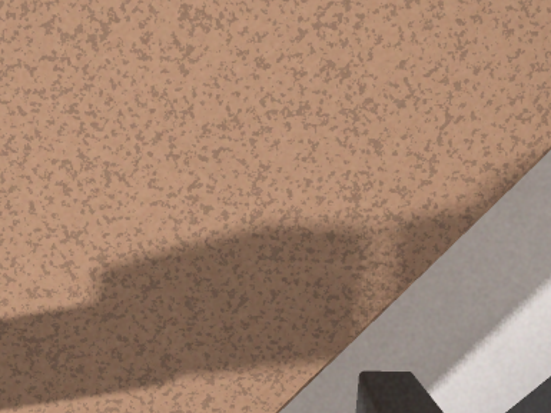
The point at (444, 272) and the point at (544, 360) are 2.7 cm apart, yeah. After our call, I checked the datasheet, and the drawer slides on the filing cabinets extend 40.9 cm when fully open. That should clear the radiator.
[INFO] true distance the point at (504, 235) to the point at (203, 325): 6.5 cm.
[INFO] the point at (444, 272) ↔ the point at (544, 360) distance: 2.7 cm.
